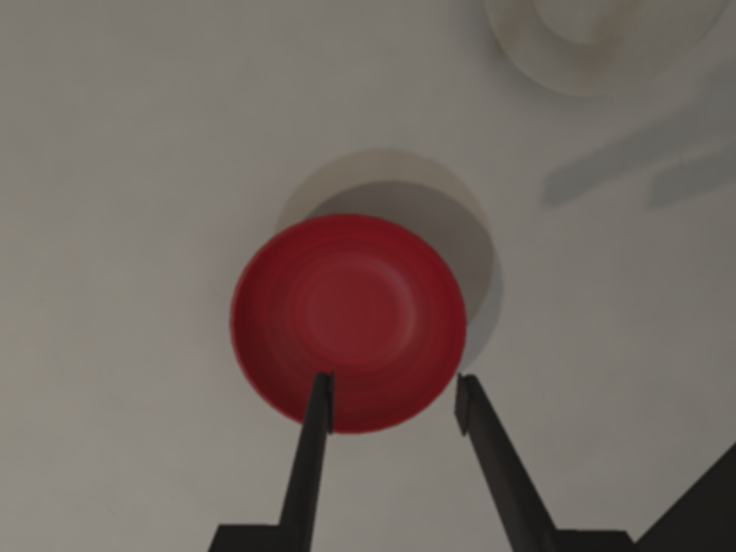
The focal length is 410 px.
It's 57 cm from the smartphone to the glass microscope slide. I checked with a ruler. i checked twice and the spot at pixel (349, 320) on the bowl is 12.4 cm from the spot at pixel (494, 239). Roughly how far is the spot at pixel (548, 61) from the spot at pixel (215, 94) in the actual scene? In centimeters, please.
Roughly 21.5 cm
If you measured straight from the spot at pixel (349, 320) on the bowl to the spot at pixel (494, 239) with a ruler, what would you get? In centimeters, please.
12.4 cm
